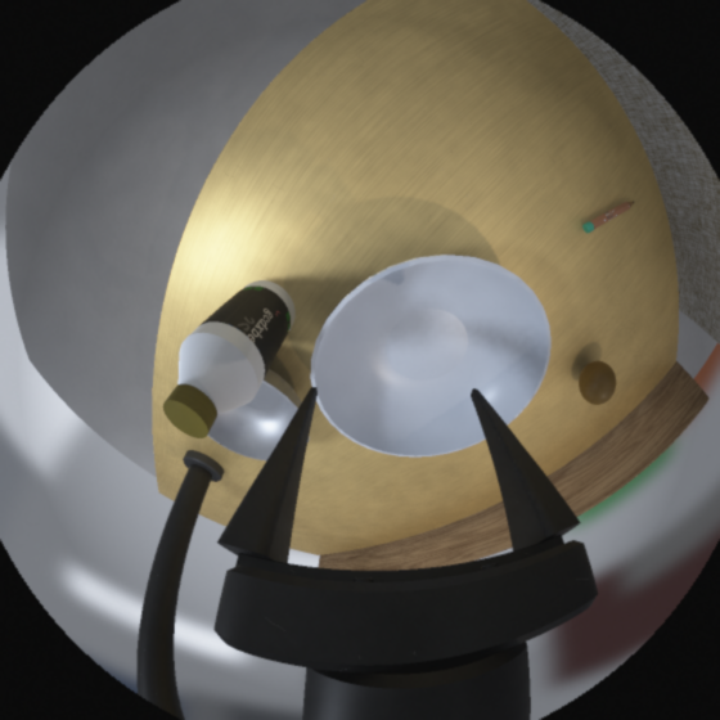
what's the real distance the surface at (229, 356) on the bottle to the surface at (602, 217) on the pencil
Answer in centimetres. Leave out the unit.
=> 33.3
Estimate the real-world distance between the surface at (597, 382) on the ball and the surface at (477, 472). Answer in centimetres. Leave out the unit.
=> 25.8
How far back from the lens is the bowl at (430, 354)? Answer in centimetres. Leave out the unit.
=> 23.4
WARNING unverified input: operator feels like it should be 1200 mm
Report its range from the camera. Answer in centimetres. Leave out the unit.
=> 23.4
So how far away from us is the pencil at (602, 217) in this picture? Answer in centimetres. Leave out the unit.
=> 12.9
